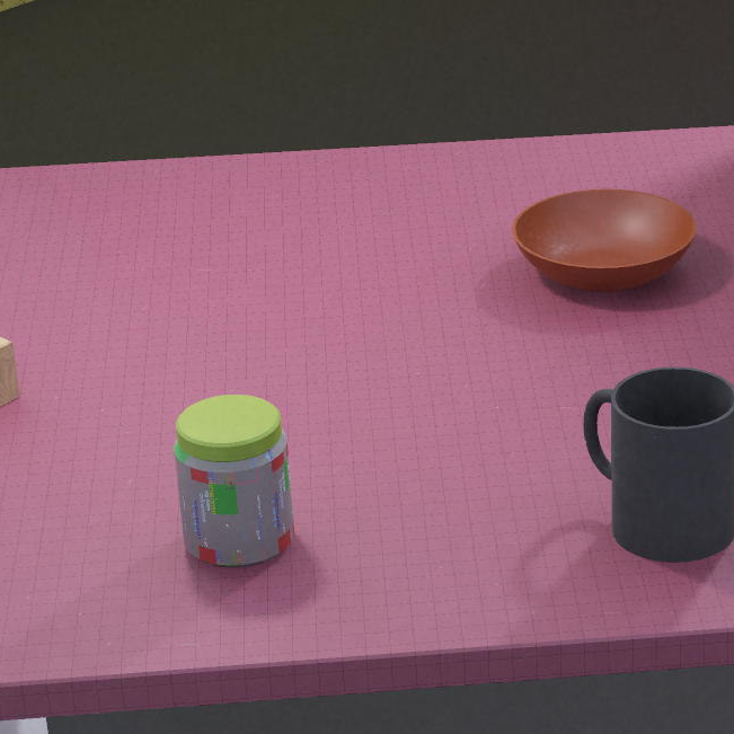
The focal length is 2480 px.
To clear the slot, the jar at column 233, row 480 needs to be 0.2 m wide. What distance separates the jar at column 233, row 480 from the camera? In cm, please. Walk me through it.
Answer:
Actual size ~ 7.5 cm
Endpoints: (179, 487), (288, 475)
Size in the image = sqrt((288 - 179)**2 + (487 - 475)**2) = 110 px
Distance from the camera = focal length * actual size / size in the image = 2480 * 7.5 / 110 = 169.1 cm
